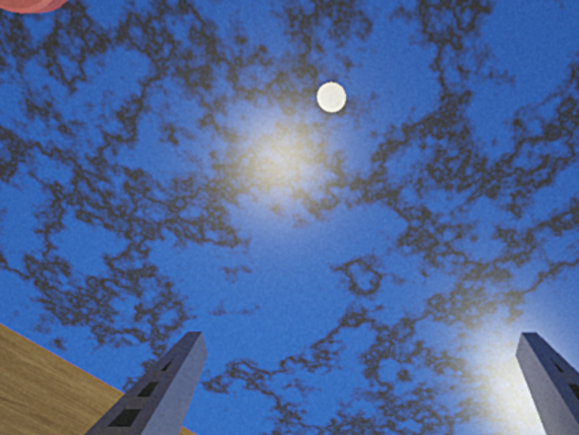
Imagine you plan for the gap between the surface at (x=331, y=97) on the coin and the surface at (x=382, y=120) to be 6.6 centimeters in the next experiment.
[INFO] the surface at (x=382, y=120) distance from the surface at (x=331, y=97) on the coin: 5.1 centimeters
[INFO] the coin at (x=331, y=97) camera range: 34.5 centimeters
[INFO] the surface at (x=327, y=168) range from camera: 37.9 centimeters
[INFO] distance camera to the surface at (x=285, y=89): 35.1 centimeters
